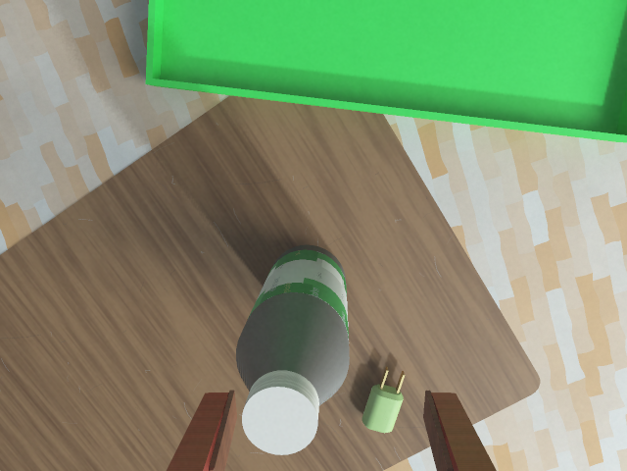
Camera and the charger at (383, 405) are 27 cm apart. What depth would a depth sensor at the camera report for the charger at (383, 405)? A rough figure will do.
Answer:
27 cm
